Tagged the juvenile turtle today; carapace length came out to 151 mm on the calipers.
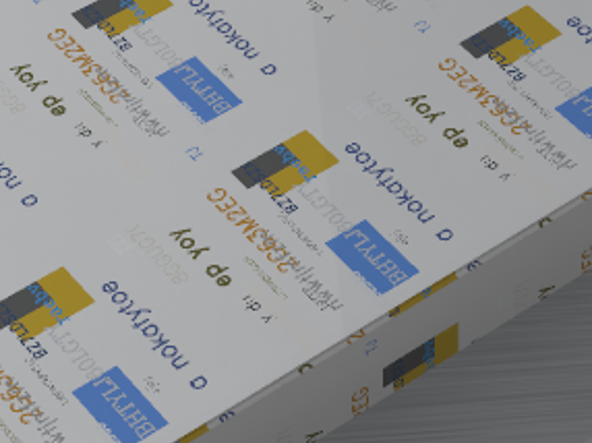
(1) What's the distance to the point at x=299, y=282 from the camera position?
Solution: About 437 mm.
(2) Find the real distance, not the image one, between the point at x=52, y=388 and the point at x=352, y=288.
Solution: About 52 mm.
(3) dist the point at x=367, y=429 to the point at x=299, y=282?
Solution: About 28 mm.
